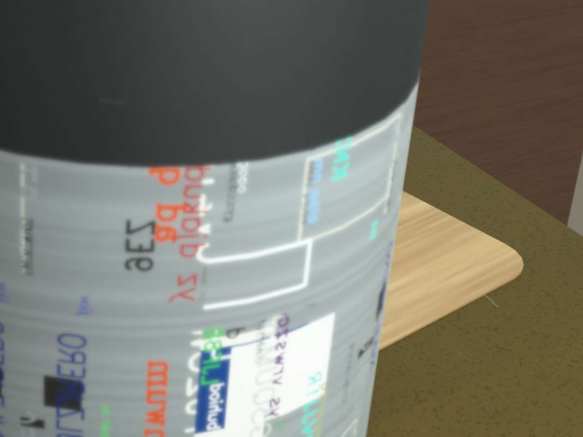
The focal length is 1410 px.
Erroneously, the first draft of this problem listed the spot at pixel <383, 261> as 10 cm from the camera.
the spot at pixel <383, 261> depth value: 21.2 cm
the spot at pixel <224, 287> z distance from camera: 18.6 cm
